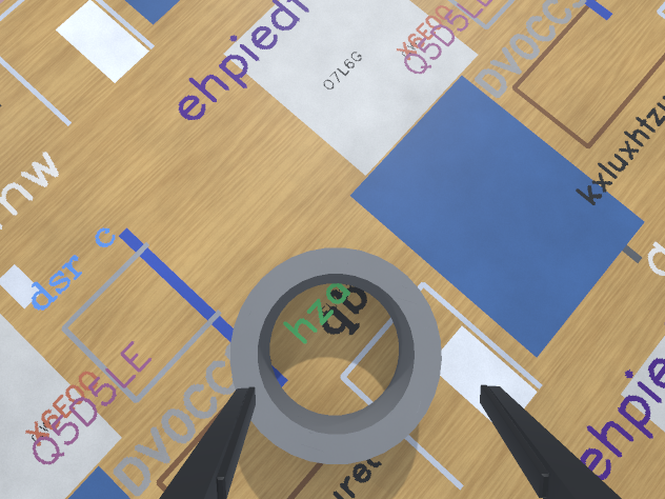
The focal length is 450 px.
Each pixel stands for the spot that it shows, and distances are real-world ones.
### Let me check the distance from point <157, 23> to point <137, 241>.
Approx. 148 millimetres

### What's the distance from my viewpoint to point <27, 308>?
Approx. 267 millimetres

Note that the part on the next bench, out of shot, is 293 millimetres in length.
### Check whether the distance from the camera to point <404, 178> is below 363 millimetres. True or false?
True

